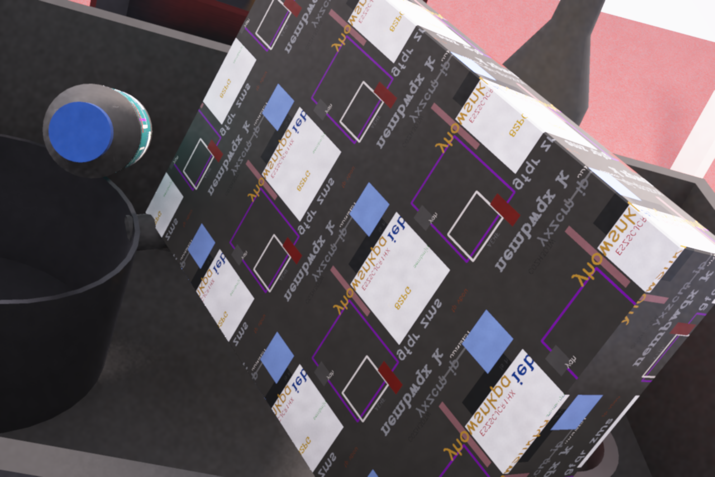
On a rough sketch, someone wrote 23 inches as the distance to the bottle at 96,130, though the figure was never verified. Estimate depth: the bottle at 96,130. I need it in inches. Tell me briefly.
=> The camera sees the bottle at 96,130 at a depth of 19 inches.
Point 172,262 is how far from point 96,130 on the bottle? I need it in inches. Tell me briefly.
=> The vector from point 96,130 on the bottle to point 172,262 has a length of 10 inches.
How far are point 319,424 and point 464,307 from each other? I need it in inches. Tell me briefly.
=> From point 319,424 to point 464,307 it is 4 inches.
